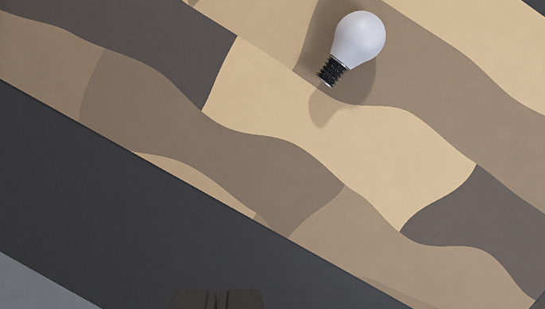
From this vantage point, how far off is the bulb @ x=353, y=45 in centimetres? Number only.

29.9

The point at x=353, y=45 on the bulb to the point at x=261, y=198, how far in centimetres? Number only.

12.9

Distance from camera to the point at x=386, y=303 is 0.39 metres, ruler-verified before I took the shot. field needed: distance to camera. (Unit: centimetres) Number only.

39

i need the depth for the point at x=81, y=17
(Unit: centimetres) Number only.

31.2

